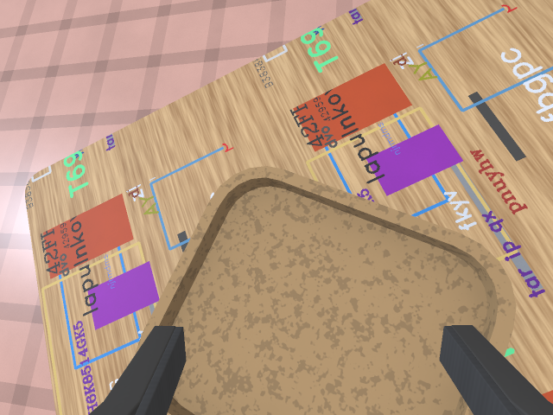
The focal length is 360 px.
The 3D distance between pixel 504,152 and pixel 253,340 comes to 0.17 m.
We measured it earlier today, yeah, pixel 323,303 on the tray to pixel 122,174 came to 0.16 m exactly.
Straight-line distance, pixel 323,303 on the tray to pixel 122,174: 0.16 m.
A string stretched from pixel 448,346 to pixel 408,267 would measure 0.083 m.
